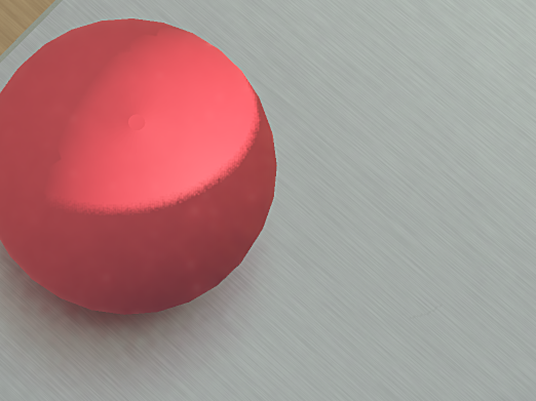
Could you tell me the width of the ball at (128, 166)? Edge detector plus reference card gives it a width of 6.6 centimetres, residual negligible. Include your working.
Real size = 6.6 cm, as given
There's nothing to calculate: the width is 6.6 cm.
